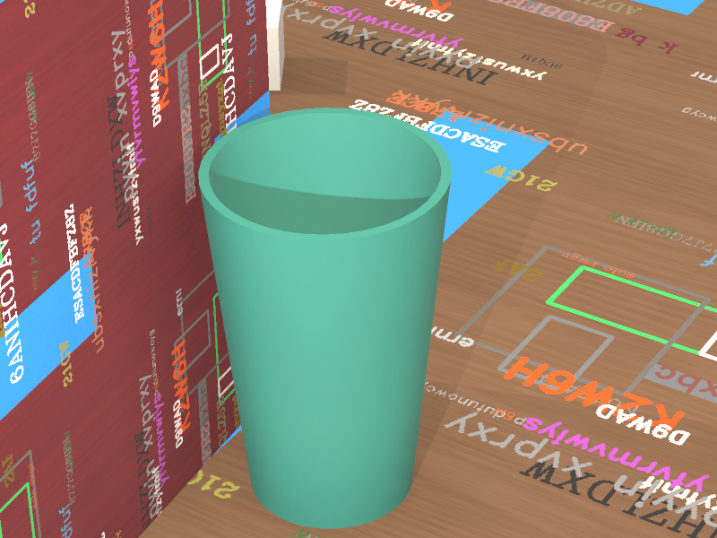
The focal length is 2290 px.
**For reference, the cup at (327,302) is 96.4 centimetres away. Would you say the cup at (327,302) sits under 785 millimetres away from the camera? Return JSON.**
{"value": false}

